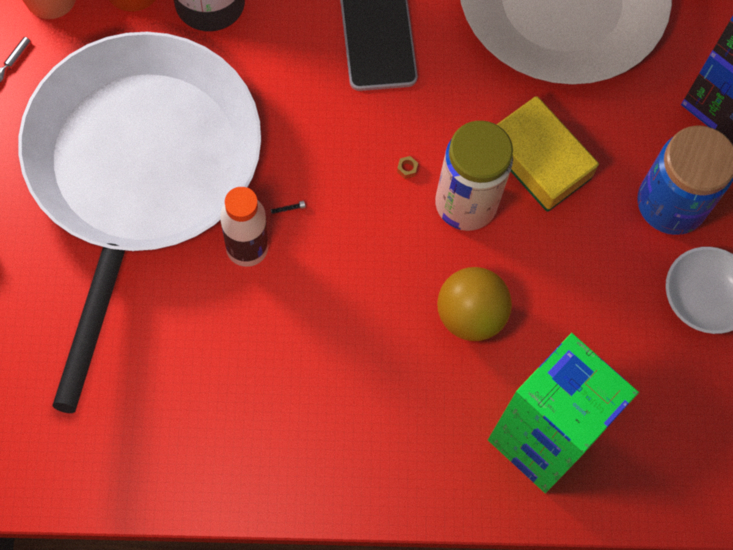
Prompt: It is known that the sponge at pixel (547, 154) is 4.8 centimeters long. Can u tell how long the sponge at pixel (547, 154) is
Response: 4.8 centimeters

